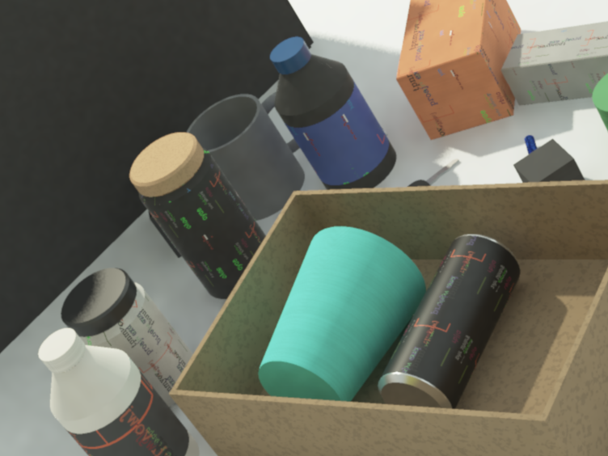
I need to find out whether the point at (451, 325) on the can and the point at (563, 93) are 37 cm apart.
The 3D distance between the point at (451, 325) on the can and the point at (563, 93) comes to 28.6 cm.
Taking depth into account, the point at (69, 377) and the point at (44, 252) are 32 cm apart.
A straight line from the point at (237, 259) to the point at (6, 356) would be 25.9 cm long.
